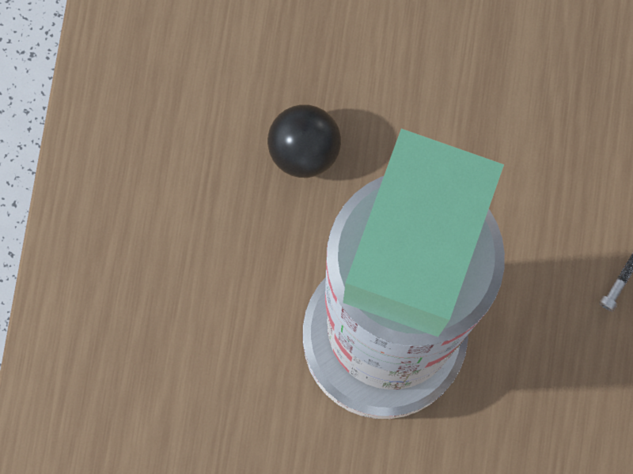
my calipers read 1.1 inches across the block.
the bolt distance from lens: 26.4 inches
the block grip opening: 1.1 inches
